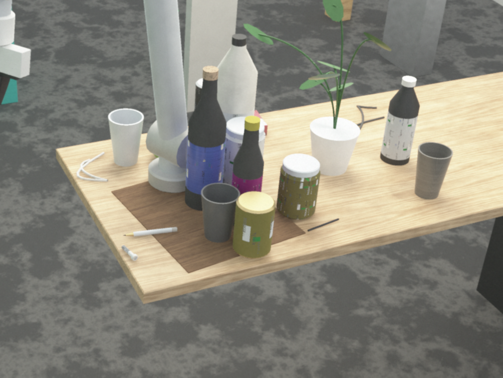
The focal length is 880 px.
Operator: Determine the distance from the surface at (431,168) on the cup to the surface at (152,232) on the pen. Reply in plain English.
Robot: Roughly 0.6 metres in a straight line.
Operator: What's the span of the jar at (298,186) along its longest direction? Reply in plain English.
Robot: I'd say 0.13 metres.
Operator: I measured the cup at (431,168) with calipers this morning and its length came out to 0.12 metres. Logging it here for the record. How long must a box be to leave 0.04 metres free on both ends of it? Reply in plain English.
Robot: That comes to 0.2 metres.
